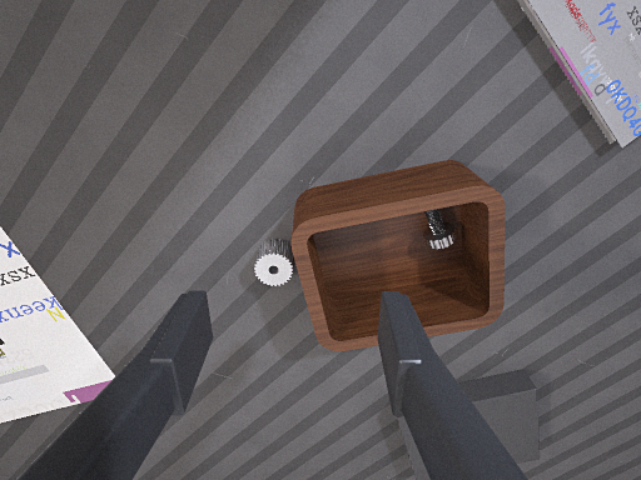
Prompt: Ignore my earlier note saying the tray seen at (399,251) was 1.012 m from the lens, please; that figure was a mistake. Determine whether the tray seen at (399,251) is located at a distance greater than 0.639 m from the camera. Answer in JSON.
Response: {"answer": false}

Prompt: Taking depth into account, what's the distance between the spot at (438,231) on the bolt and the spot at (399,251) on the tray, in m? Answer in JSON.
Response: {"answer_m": 0.03}

